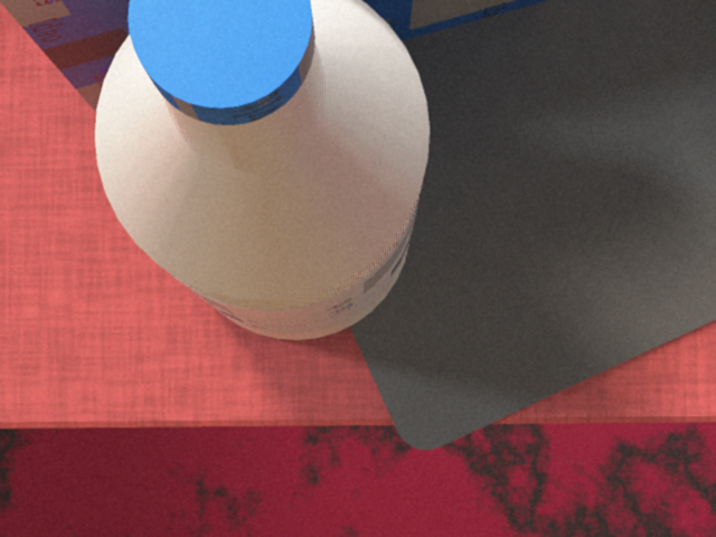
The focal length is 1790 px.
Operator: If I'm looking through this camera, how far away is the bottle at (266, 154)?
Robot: Roughly 342mm from the viewpoint.
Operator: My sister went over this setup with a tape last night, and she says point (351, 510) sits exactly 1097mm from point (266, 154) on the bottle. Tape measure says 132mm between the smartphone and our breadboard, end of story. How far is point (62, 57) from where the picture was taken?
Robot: The depth is 492mm.
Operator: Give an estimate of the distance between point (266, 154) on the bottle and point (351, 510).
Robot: 1097mm, going by the figure you gave.
